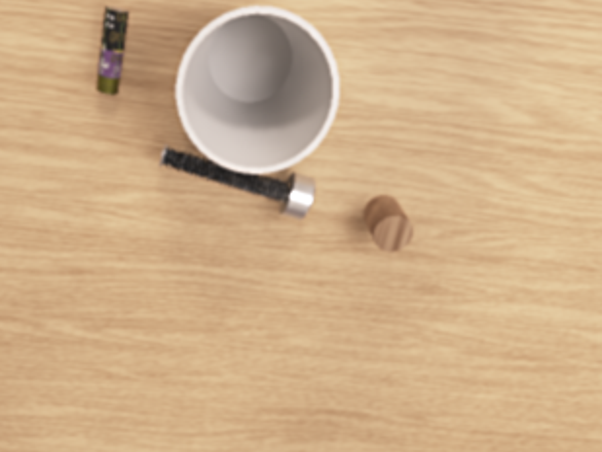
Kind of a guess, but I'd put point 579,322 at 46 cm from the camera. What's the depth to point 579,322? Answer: Around 55.7 cm.
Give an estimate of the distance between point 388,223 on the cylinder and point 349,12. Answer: About 13.5 cm, straight-line.
